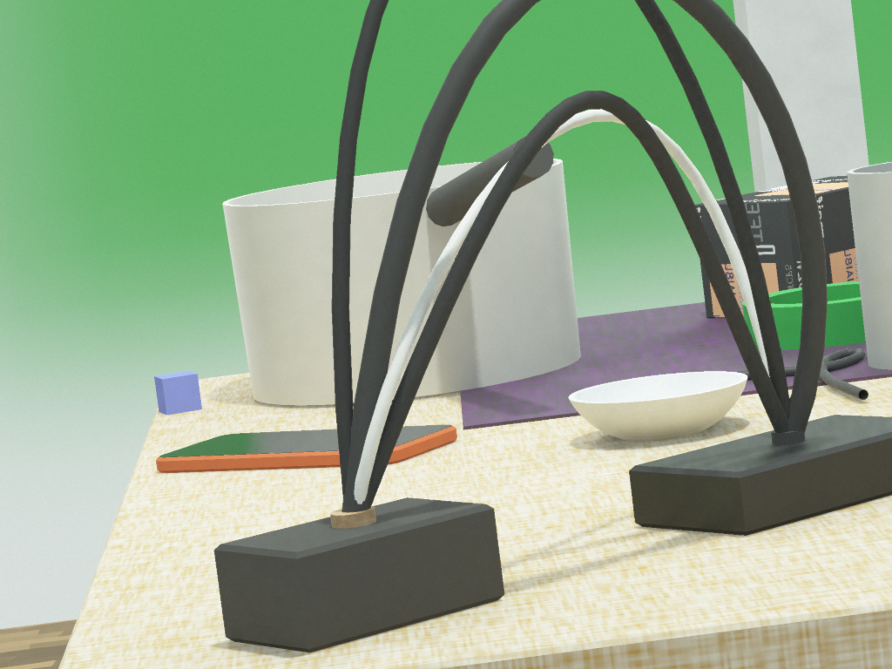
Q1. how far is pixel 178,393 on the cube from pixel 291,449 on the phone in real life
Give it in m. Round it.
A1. Close to 0.3 m.

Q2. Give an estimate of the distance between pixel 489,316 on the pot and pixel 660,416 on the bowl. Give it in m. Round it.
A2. 0.3 m or so.

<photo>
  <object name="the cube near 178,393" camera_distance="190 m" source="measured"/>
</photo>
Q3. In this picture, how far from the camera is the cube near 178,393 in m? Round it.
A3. That 190 m doesn't fit this picture. I'd estimate 1.9 m.

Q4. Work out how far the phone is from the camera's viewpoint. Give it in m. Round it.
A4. It's roughly 1.7 m from the lens.

